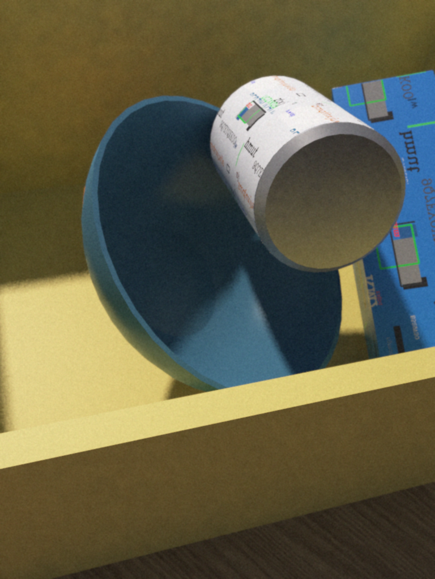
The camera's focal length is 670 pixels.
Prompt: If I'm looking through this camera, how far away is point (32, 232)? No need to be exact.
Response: around 50 centimeters

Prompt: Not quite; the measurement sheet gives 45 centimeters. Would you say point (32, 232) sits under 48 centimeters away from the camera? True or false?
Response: true

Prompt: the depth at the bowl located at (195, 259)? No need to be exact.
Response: around 38 centimeters

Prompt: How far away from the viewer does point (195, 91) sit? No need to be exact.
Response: around 44 centimeters

